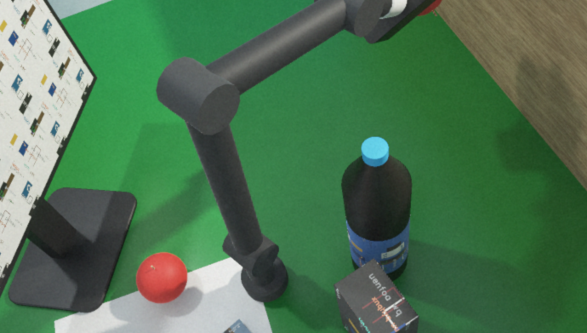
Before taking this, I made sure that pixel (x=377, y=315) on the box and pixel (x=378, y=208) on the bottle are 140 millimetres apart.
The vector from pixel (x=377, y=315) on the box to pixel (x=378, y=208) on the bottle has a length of 140 millimetres.
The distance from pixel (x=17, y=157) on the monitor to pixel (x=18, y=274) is 268 millimetres.
